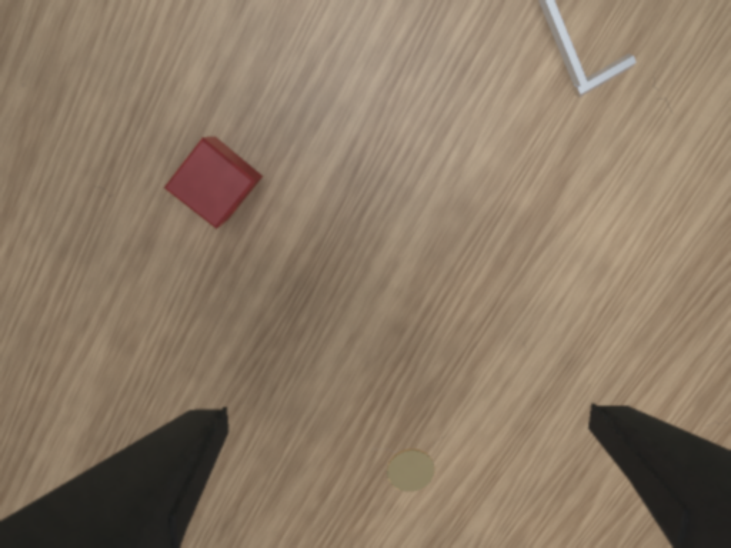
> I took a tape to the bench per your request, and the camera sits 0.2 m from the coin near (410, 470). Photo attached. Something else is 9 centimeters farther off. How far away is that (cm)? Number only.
29
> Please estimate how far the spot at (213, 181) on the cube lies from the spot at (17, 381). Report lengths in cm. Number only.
10.8
